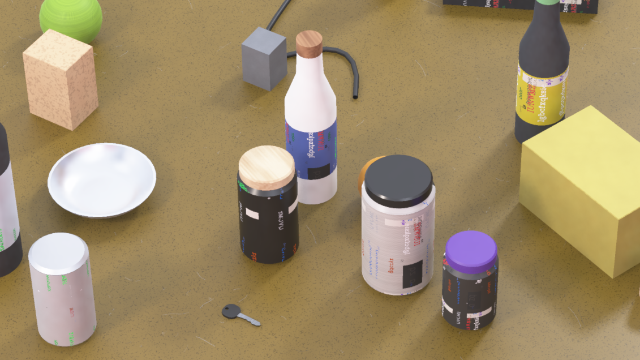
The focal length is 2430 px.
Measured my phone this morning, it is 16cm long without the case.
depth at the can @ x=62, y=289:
266cm
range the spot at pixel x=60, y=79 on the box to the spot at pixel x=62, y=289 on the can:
37cm
